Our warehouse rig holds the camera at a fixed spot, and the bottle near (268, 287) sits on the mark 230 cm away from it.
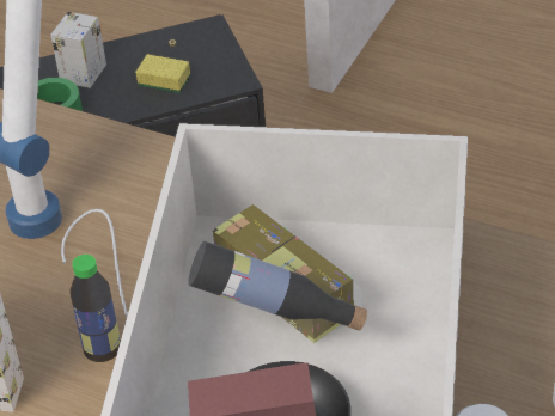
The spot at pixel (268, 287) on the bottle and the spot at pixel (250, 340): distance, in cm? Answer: 19 cm
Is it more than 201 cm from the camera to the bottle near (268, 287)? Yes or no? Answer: yes
